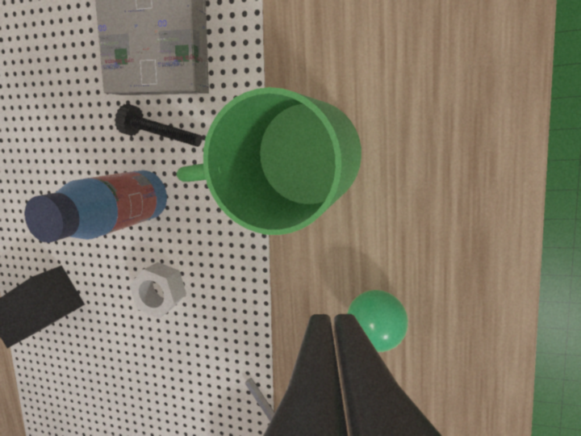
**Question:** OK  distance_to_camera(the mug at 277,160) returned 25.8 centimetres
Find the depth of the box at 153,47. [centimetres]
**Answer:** 24.9

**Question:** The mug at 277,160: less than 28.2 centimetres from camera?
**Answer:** yes

